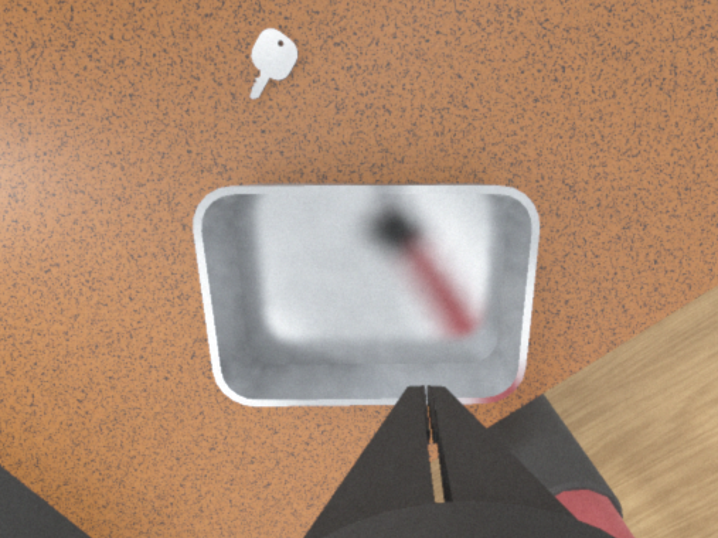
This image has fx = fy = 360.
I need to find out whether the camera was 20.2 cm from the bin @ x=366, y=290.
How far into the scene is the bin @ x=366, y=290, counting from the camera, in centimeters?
28.2
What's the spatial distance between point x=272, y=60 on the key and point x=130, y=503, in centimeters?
39.7
